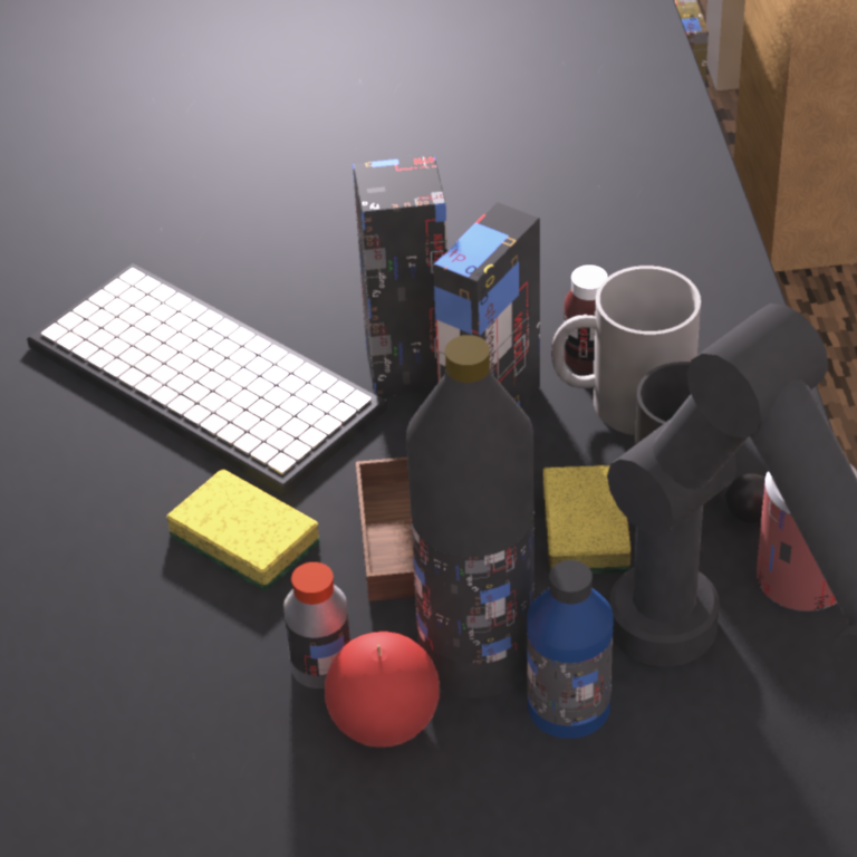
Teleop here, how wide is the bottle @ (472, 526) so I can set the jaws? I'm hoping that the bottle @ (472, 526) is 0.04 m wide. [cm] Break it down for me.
Distance ~ 156.4 cm
Endpoints: (410, 517), (532, 516)
Size in pixels = sqrt((532 - 410)**2 + (517 - 516)**2) = 122 px
Focal length ~ 2230 px
True size = distance * size in pixels / focal length = 156.4 * 122 / 2230 = 8.6 cm
